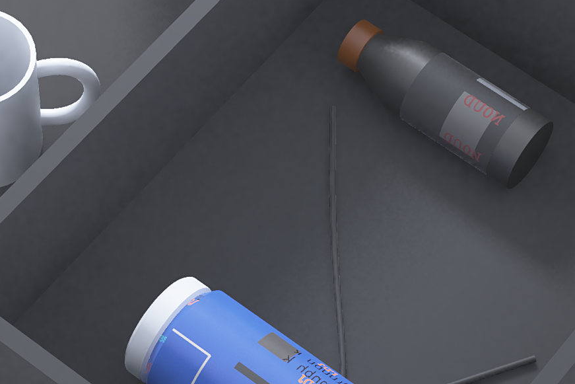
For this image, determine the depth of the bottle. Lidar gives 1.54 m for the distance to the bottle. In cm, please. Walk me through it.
Distance = 154.0 cm (as stated)
No estimate is needed, so the answer is 154.0 cm.
